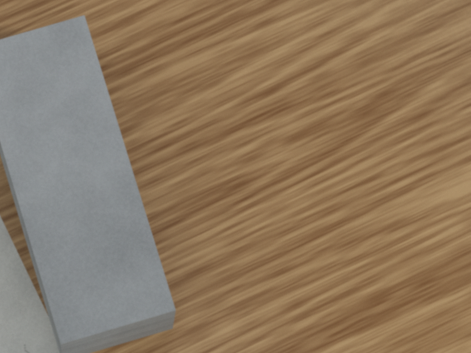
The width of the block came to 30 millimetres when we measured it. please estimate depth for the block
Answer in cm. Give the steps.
Actual span = 3.0 cm (from the question)
Edges: (15, 205), (132, 170)
Span in the image = √((132 - 15)² + (205 - 170)²) = 122 px
Focal length ≈ 2880 px
Depth = focal length × actual span / span in the image = 2880 × 3.0 / 122 = 70.8 cm
